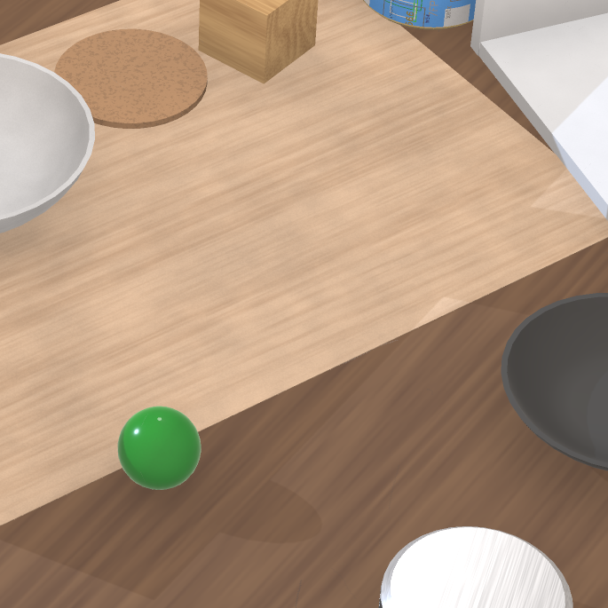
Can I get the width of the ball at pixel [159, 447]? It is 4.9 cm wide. 4.9 cm
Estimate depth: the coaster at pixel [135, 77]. 171.7 cm
